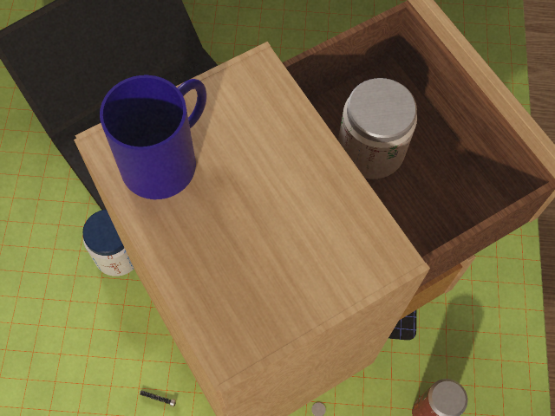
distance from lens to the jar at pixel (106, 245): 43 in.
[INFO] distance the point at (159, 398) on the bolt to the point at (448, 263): 19 in.
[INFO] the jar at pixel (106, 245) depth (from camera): 43 in.
